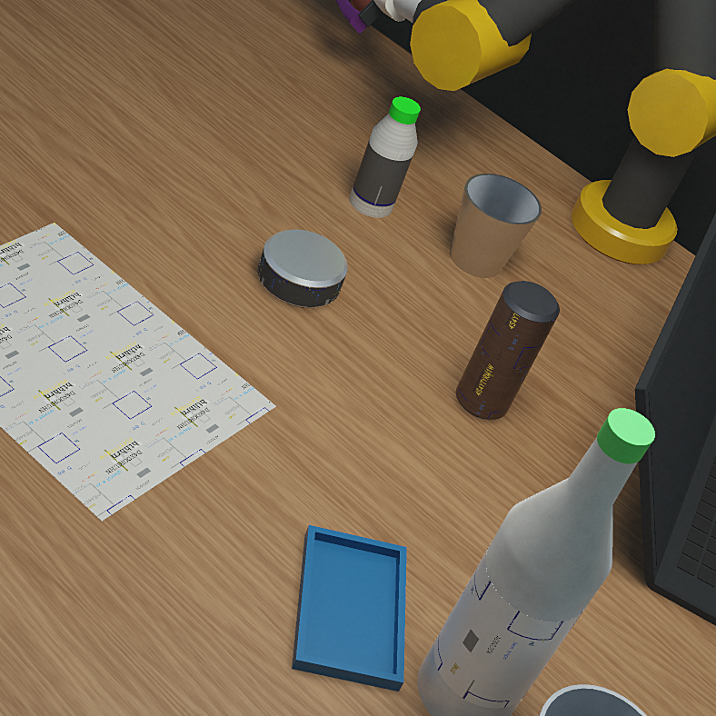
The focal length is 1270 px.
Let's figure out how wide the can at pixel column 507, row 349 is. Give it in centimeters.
5.2 cm.
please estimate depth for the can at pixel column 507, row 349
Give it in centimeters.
112.7 cm.
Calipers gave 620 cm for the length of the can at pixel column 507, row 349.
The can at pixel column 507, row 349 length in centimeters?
It looks closer to 13.9 cm, so I'd double-check that 620 cm.
